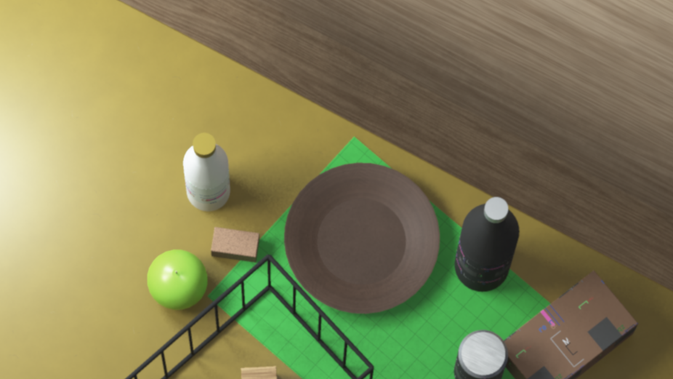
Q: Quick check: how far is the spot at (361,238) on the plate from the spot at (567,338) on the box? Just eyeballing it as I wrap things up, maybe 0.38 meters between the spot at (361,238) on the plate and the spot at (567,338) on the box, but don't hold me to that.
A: 0.32 meters
